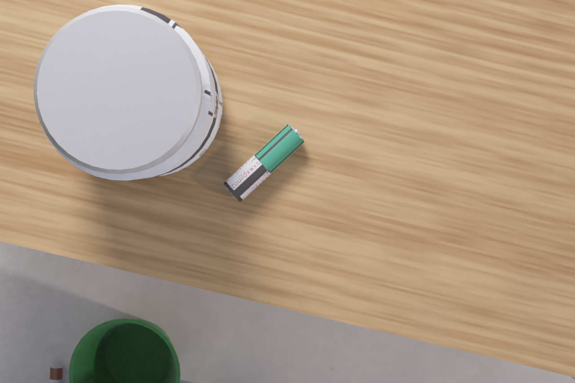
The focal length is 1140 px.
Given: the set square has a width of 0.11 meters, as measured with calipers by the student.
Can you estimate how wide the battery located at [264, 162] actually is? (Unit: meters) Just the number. 0.014
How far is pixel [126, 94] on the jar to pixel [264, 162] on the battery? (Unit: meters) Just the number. 0.14
